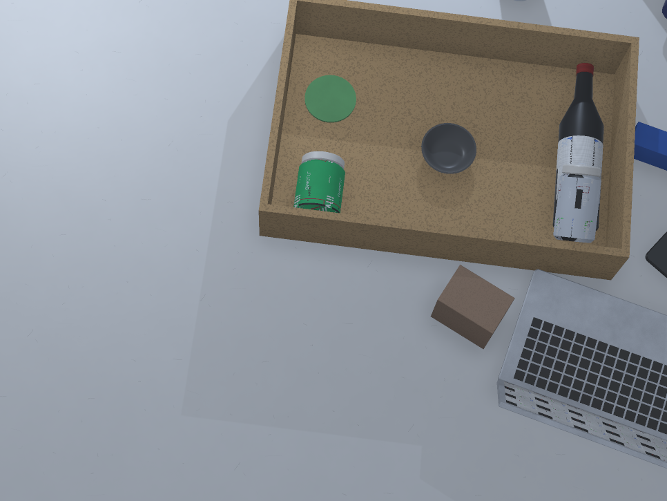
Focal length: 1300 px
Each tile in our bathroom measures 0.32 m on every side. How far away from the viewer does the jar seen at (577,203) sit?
2.08 m
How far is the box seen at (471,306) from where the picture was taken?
2.07 m
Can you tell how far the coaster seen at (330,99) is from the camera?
2.28 m
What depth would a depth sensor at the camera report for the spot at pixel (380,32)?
2.28 m
